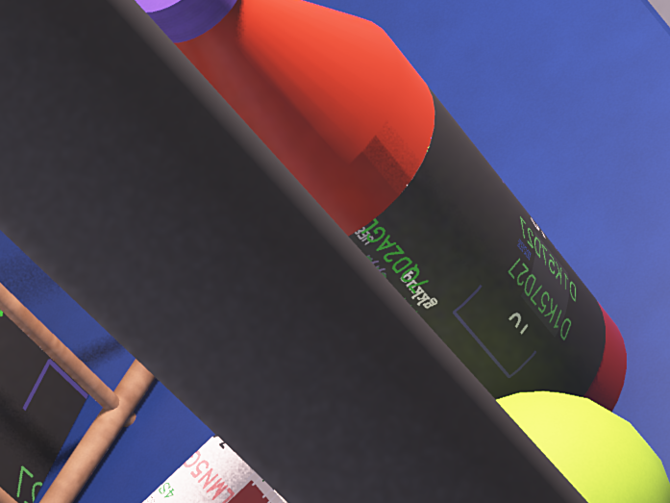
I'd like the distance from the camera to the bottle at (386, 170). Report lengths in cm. around 73.1 centimeters
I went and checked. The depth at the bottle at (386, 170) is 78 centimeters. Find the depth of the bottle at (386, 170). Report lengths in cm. 78 centimeters
